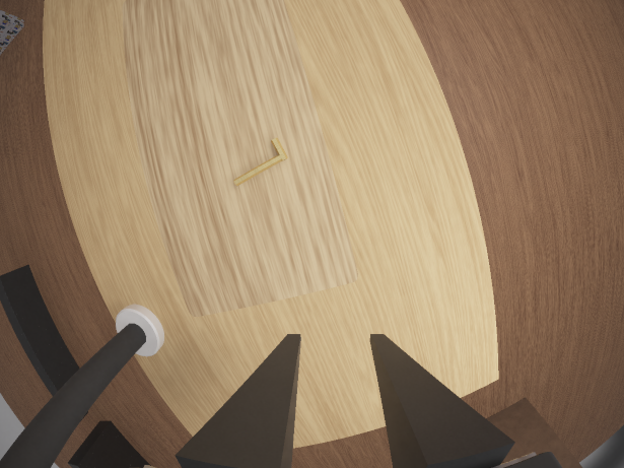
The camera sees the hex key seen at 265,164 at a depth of 13.8 inches.
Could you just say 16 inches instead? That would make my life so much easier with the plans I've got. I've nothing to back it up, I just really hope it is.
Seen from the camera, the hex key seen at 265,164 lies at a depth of 13.8 inches.
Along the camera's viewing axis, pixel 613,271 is 49.7 inches out.
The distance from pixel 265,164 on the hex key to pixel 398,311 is 10.7 inches.
